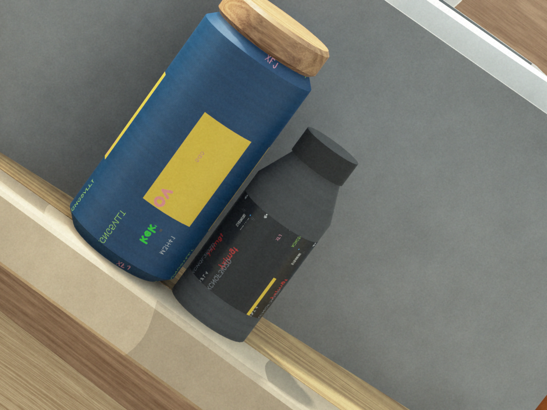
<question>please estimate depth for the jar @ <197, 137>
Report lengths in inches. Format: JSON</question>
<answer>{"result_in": 38.9}</answer>
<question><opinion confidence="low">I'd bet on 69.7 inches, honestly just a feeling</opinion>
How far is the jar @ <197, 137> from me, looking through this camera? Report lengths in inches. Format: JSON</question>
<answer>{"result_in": 38.9}</answer>
